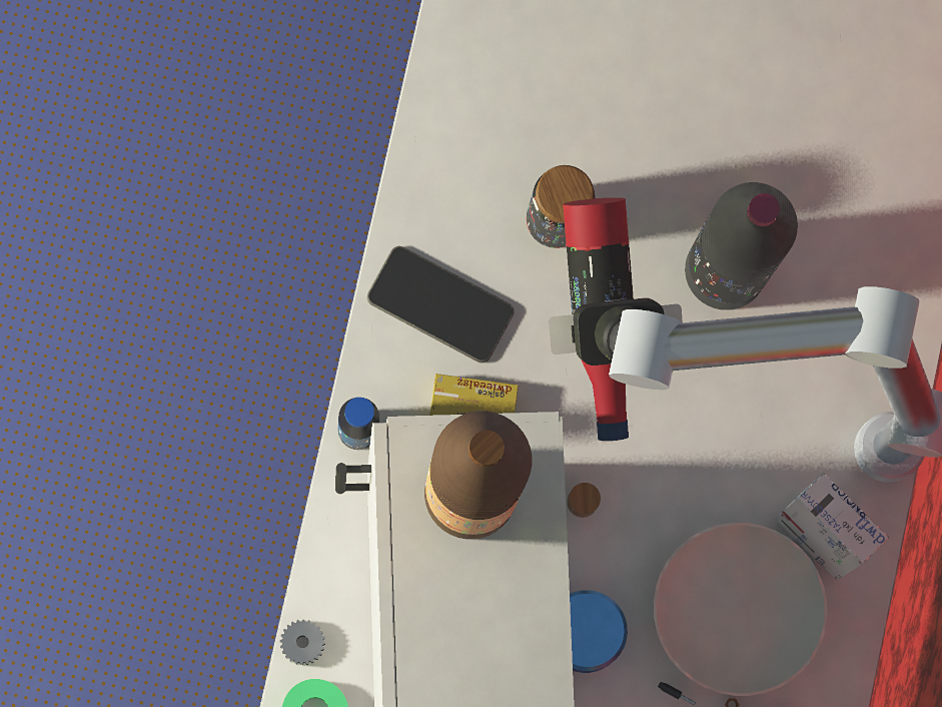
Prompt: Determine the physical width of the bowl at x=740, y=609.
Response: roughly 0.18 m

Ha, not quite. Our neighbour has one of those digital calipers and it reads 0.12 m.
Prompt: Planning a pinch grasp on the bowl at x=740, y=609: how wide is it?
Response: 0.12 m

